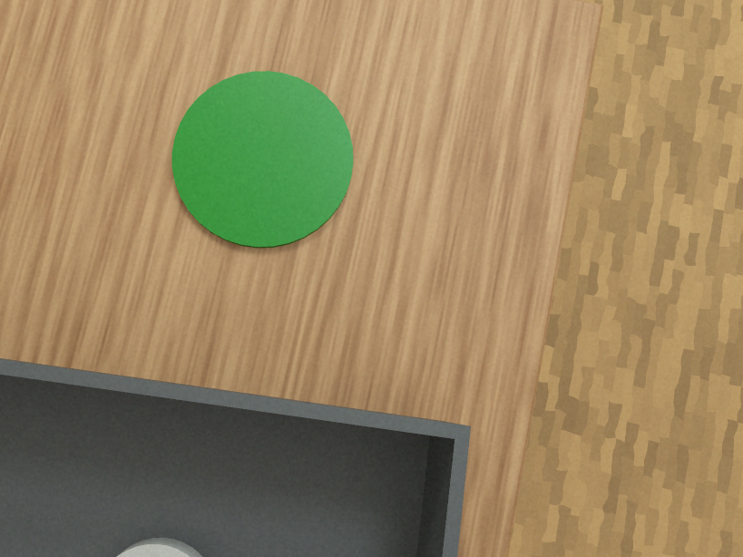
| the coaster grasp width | 92 mm |
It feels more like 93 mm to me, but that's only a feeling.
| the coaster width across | 92 mm |
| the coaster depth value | 455 mm |
